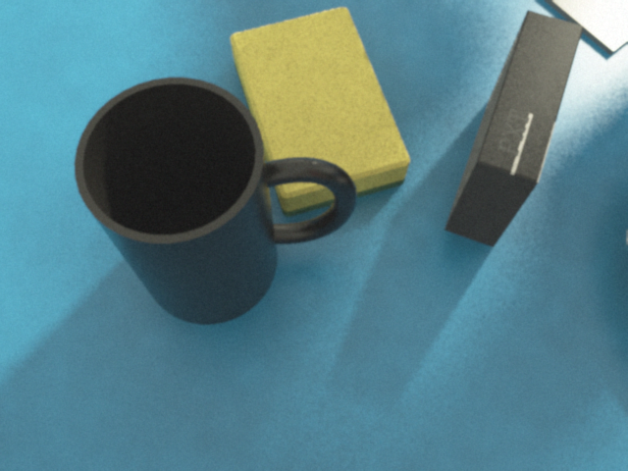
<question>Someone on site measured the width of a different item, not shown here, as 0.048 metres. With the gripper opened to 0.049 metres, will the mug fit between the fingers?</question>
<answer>No</answer>
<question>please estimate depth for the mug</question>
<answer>0.324 metres or so.</answer>
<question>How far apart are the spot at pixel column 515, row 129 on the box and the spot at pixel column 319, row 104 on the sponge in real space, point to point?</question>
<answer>Estimated: 0.104 metres.</answer>
